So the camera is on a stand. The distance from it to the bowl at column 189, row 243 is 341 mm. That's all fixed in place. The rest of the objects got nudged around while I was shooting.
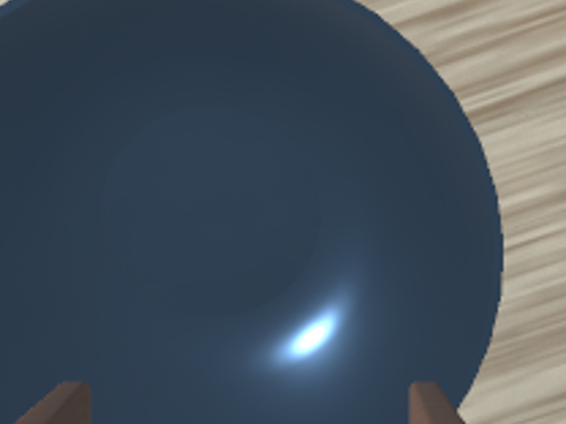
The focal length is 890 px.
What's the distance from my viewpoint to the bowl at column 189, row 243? 341 mm
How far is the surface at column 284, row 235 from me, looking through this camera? Roughly 339 mm
